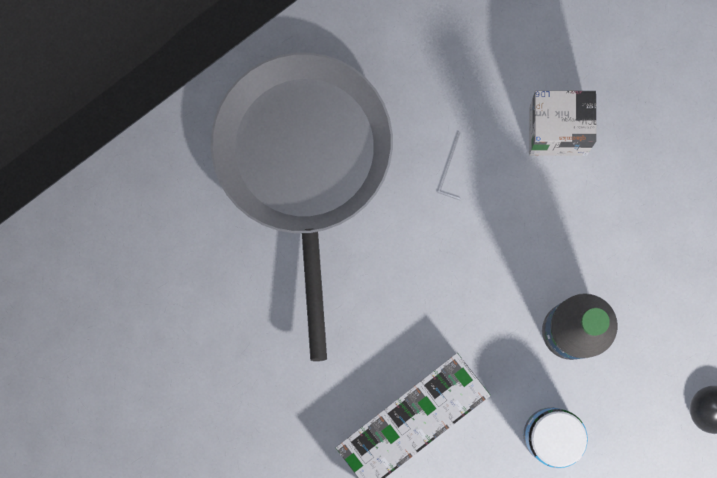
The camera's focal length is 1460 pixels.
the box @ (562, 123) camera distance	1.82 m
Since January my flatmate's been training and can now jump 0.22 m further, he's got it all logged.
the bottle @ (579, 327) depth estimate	1.65 m
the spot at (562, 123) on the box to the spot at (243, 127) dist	0.43 m
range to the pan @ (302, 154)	1.95 m
